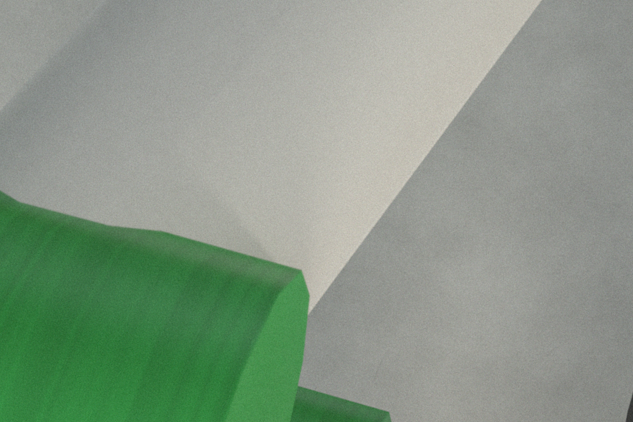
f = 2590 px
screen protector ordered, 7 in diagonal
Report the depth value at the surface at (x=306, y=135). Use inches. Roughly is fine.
21 in
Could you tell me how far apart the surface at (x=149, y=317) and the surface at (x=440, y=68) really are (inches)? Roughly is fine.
5 in
